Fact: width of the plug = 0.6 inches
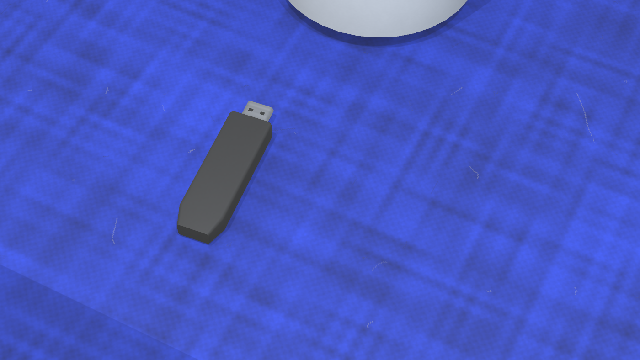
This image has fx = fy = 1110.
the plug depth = 13.3 inches
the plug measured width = 0.6 inches
